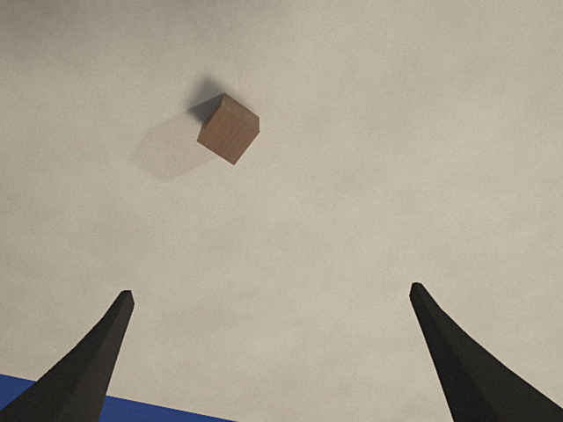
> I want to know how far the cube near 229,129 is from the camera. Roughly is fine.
18 cm
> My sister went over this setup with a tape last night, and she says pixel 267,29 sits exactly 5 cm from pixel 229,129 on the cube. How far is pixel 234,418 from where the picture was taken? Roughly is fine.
35 cm
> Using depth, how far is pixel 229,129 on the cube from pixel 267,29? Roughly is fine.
5 cm
